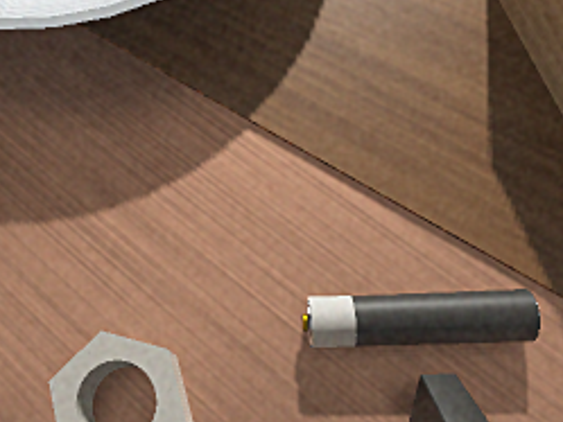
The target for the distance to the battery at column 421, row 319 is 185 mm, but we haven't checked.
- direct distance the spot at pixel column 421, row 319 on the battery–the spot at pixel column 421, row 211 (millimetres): 28
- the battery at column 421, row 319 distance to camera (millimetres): 142
